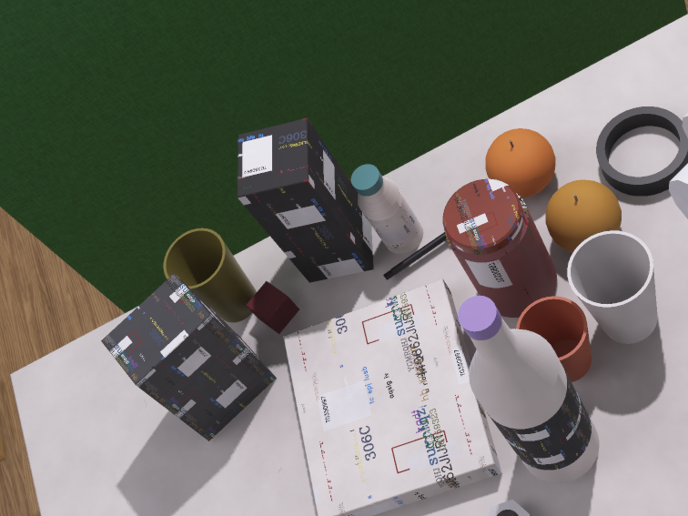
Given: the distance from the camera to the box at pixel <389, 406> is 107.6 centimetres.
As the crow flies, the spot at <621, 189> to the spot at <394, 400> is 27.6 centimetres.
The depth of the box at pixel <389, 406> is 107.6 centimetres.
